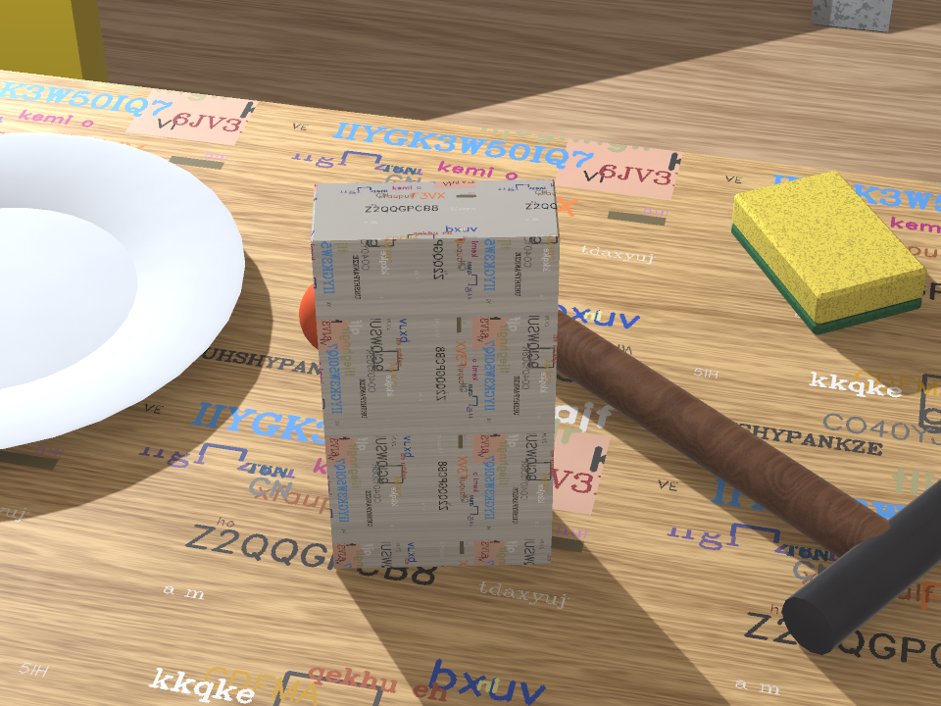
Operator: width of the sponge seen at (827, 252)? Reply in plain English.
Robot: Measured across, the sponge seen at (827, 252) comes to 64 mm.
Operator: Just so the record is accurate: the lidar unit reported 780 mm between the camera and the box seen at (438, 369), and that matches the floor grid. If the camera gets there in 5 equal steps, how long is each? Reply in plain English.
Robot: Going by the figure you gave, it's 156 mm.
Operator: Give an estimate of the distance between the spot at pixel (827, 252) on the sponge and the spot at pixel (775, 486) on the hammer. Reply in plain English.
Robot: Measured in 3D, the distance from the spot at pixel (827, 252) on the sponge to the spot at pixel (775, 486) on the hammer is 167 mm.
